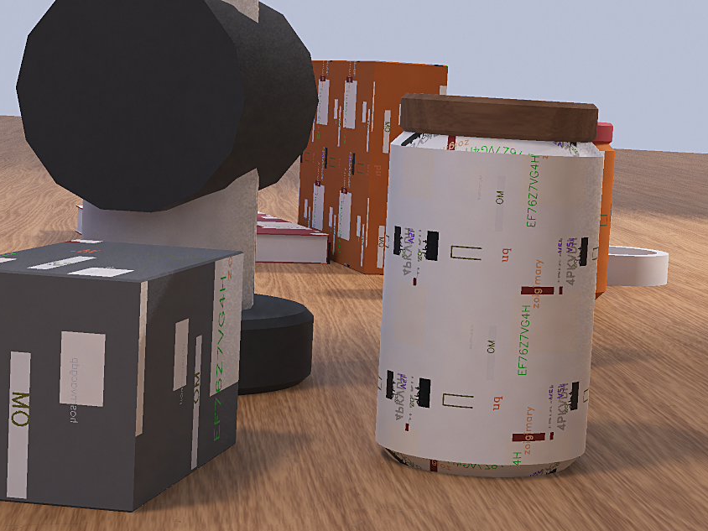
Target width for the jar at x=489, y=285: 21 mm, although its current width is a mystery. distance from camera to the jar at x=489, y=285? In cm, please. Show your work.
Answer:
True span ≈ 8.1 cm
Edge pixels: (384, 281), (595, 293)
Span in pixels = √((595 − 384)² + (293 − 281)²) = 211 px
Focal length ≈ 1820 px
Depth = focal length × true span ÷ span in pixels = 1820 × 8.1 ÷ 211 = 69.9 cm
